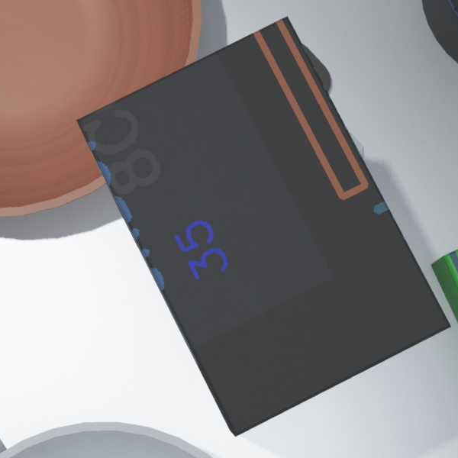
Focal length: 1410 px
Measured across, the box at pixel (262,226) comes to 0.063 meters.
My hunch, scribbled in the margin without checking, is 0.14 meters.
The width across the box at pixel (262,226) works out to 0.063 meters.
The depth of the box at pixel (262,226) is 0.366 meters.
